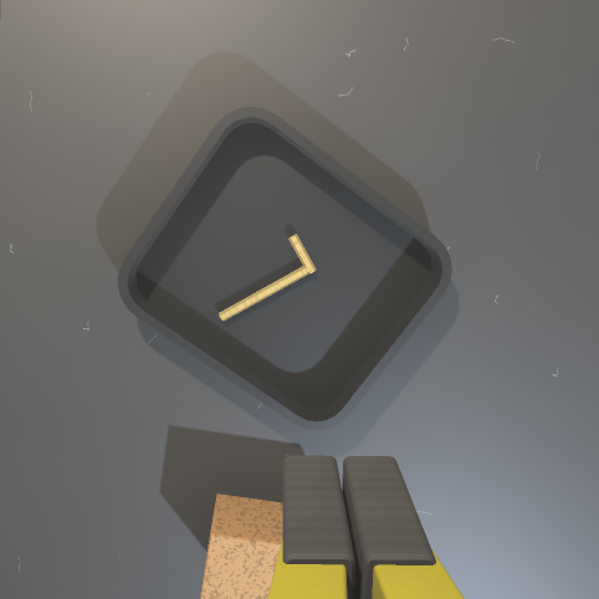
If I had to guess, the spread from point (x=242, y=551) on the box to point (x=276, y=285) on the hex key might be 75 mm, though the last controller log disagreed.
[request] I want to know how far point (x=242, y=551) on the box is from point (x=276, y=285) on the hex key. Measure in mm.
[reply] 164 mm
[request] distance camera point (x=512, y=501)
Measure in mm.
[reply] 383 mm
